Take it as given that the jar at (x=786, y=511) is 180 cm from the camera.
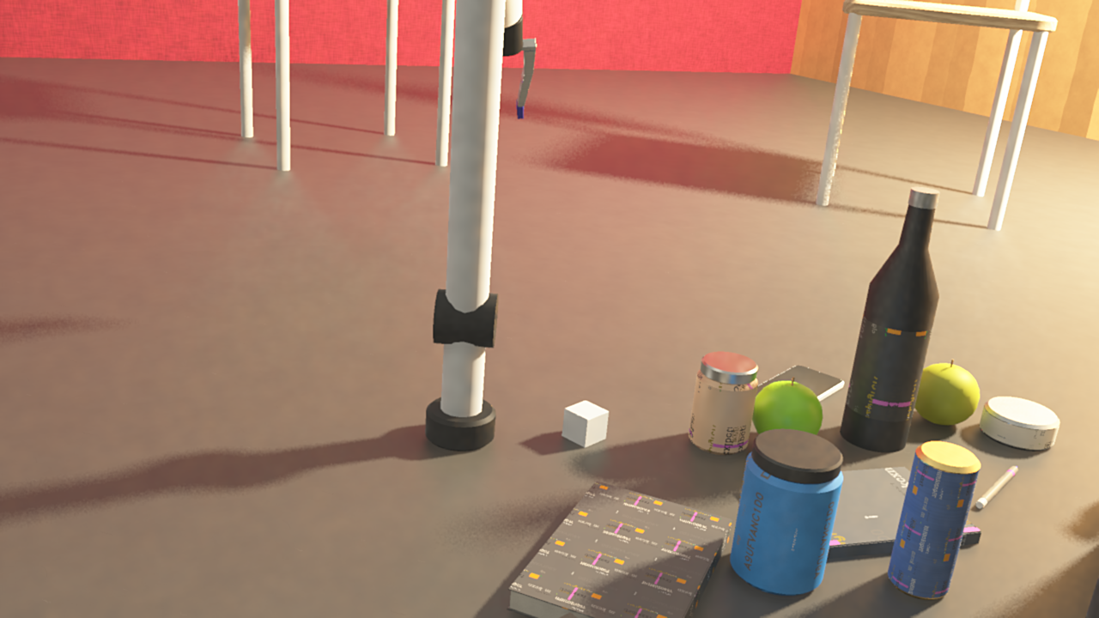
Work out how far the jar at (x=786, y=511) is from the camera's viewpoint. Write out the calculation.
Distance from the camera ~ 180.0 cm (given)
Answer: 180.0 cm
